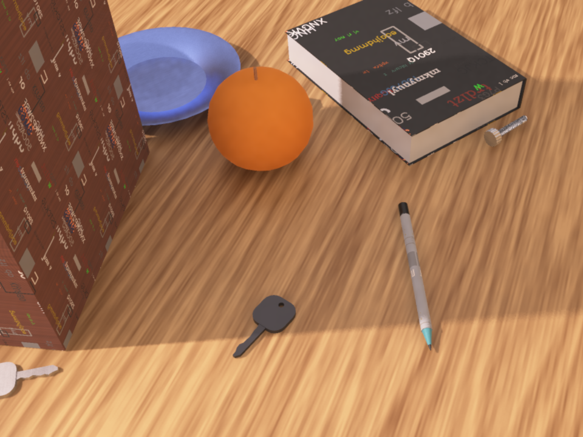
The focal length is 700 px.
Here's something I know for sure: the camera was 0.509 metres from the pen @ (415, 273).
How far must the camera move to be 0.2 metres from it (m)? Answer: 0.309 metres
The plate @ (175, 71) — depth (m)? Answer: 0.702 metres
